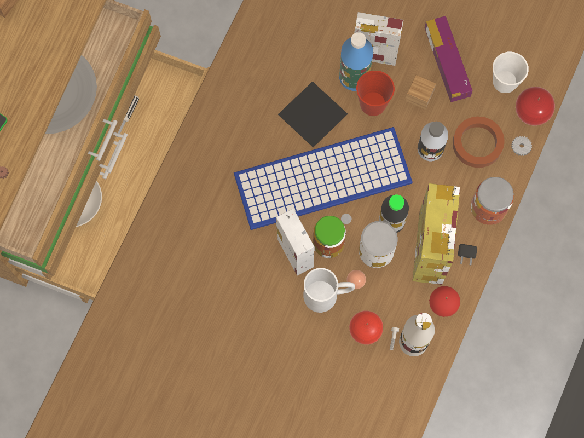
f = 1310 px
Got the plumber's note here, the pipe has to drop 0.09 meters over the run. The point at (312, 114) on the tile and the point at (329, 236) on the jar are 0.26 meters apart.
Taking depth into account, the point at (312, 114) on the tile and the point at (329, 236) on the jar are 0.26 meters apart.
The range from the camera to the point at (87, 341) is 2.17 meters.
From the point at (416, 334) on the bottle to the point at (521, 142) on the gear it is 0.43 meters.
